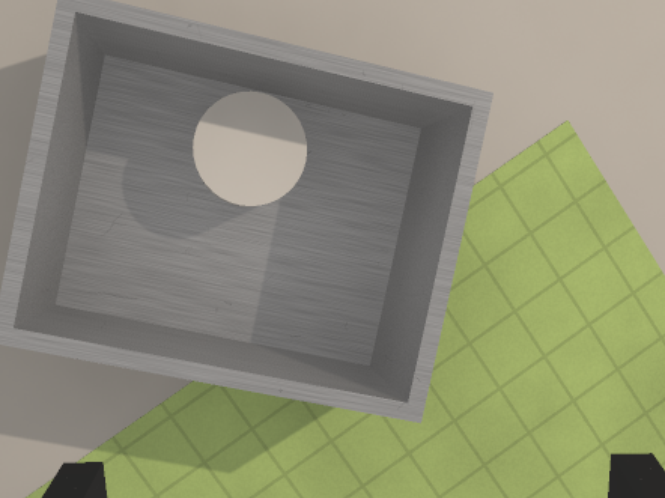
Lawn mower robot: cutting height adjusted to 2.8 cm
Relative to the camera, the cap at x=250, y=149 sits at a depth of 22.2 cm.
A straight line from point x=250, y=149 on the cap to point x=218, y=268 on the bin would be 4 cm long.
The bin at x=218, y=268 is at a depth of 24.5 cm.
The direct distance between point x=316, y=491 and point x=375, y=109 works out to 11.3 cm.
